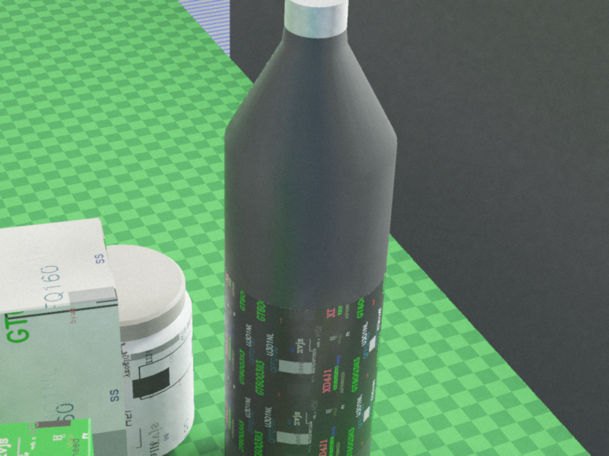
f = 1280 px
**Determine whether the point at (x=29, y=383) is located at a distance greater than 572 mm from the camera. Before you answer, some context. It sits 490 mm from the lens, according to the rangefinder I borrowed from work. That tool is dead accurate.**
nope

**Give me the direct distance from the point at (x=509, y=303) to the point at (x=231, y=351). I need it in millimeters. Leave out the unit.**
430

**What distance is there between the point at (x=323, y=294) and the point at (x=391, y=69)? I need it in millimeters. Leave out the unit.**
549

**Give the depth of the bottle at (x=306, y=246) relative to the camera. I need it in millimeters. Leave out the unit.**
518

